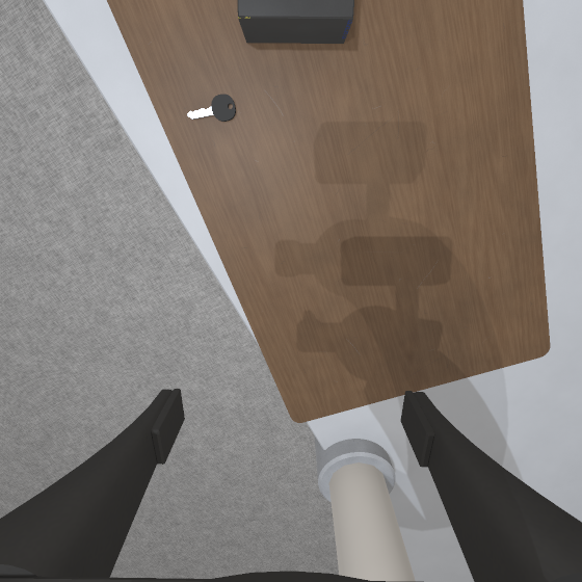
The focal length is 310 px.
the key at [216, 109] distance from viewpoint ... 24.7 cm
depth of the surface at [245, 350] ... 111.9 cm
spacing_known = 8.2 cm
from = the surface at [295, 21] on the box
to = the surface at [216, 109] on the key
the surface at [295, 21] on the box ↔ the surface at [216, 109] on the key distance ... 8.2 cm
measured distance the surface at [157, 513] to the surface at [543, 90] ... 182.1 cm
